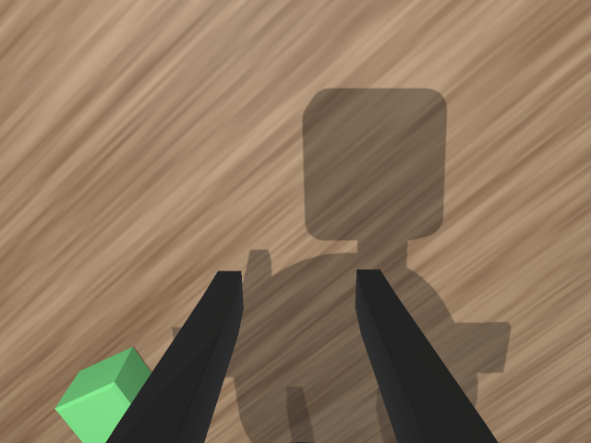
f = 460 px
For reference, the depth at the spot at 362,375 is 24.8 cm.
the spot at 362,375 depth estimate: 24.8 cm
